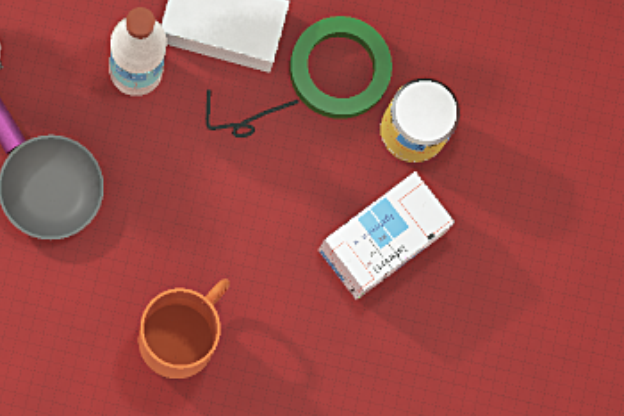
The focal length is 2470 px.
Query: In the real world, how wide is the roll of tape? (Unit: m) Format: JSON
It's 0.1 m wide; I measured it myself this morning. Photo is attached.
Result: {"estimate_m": 0.1}
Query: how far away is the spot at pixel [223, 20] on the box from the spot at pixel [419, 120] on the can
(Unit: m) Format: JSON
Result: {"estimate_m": 0.2}
